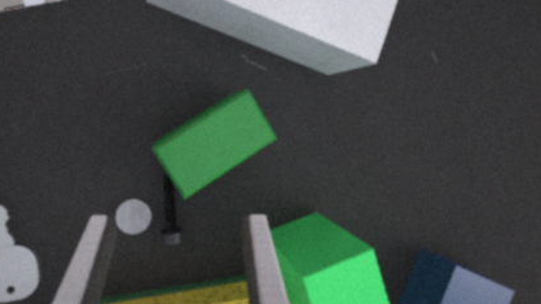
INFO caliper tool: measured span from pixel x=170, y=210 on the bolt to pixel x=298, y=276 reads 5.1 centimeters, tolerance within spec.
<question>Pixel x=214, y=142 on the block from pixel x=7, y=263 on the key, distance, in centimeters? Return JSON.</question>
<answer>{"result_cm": 9}</answer>
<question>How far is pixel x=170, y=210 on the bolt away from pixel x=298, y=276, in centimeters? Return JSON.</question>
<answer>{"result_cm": 5.1}</answer>
